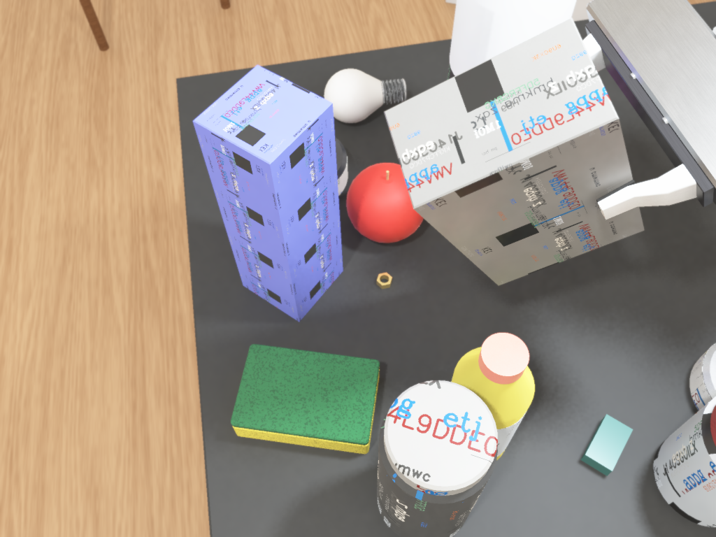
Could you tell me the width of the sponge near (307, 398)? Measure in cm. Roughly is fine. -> 8 cm
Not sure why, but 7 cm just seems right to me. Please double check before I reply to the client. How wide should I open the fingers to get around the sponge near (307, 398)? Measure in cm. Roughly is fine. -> 8 cm
